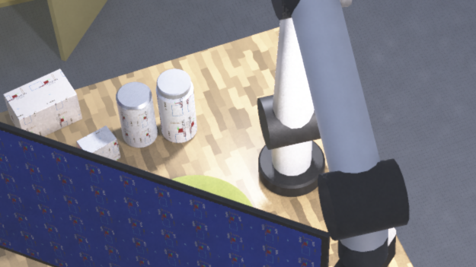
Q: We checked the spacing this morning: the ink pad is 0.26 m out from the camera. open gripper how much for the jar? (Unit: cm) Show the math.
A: Depth ≈ 219.5 cm
Edge pixels: (158, 107), (194, 104)
Apparent size = sqrt((194 - 158)^2 + (107 - 104)^2) = 36 px
Focal length ≈ 1200 px
Real size = depth * apparent size / focal length = 219.5 * 36 / 1200 = 6.6 cm
